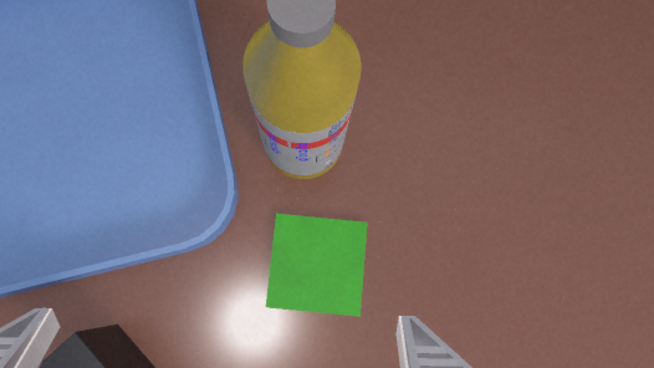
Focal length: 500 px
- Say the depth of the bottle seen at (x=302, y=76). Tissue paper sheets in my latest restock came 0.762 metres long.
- I'd estimate 0.246 metres.
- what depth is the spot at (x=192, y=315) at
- About 0.386 metres from the camera.
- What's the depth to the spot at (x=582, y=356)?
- It's 0.392 metres away.
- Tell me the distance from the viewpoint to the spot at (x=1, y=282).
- Somewhere near 0.382 metres.
